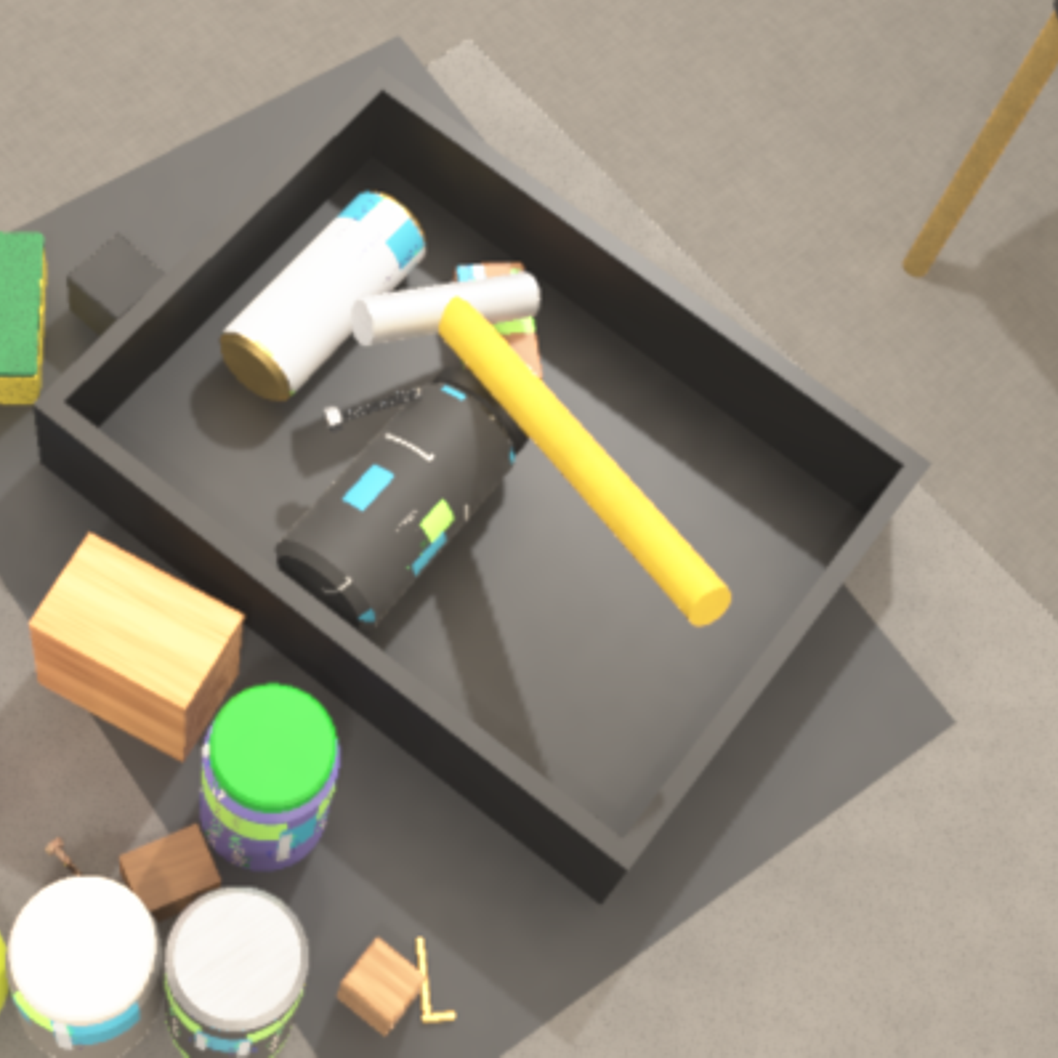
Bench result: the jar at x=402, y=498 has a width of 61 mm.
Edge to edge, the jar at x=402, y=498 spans 61 mm.
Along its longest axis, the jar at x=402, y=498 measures 136 mm.
